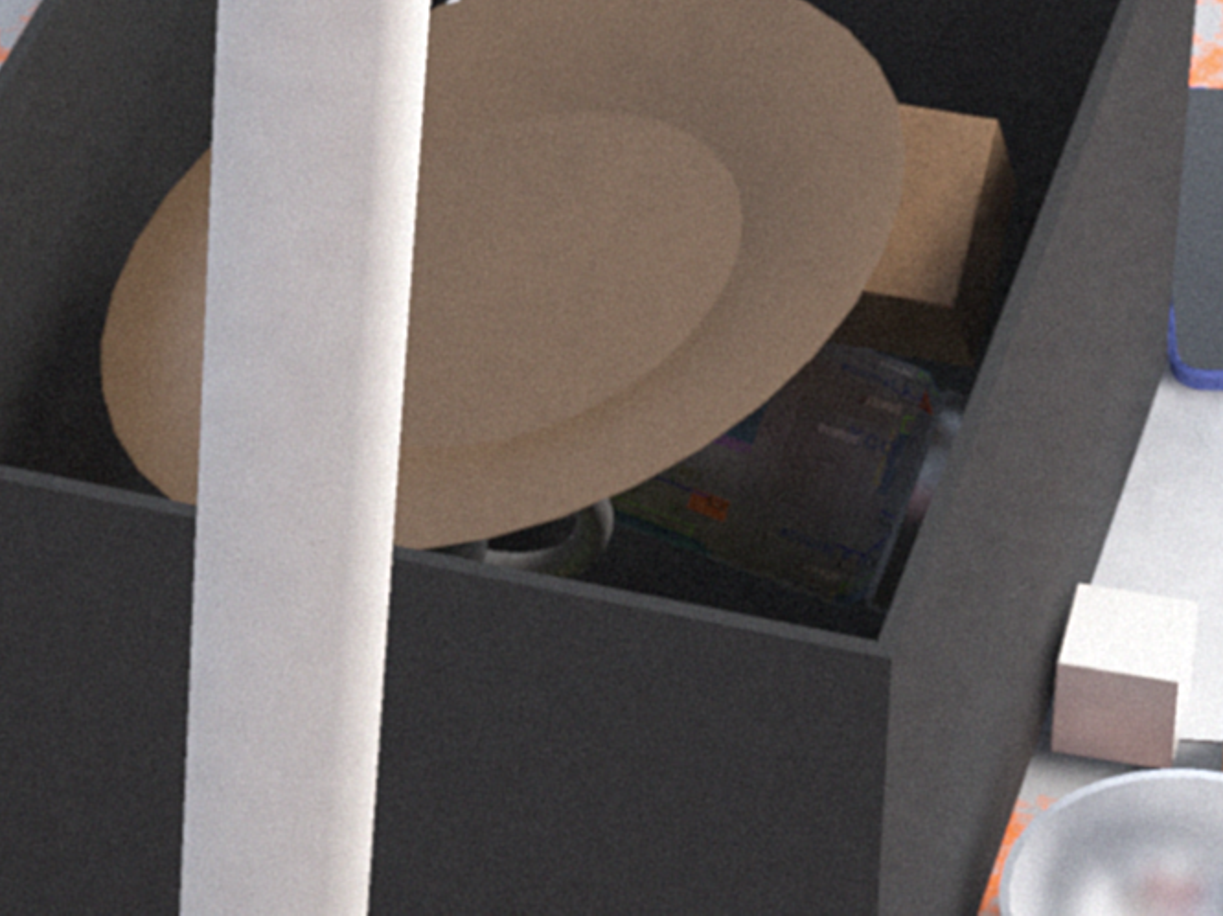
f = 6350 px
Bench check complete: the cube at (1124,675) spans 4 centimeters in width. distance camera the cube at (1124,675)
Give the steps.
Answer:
Physical size = 4.0 cm (your figure)
Endpoints: (1057, 666), (1188, 687)
Size in the image = √((1188 − 1057)² + (687 − 666)²) = 133 px
Depth = focal length × physical size / size in the image = 6350 × 4.0 / 133 = 191.0 cm
